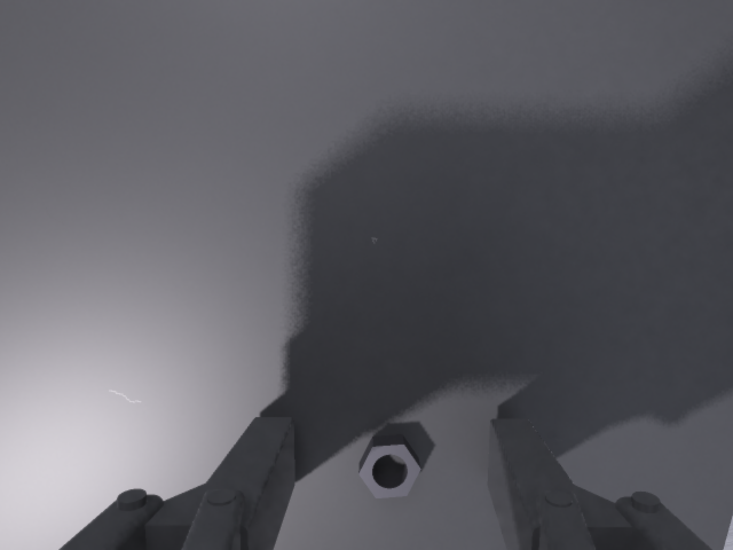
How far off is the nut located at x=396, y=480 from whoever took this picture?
143 millimetres
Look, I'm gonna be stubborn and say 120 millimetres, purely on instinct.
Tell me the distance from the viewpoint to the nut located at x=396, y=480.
143 millimetres
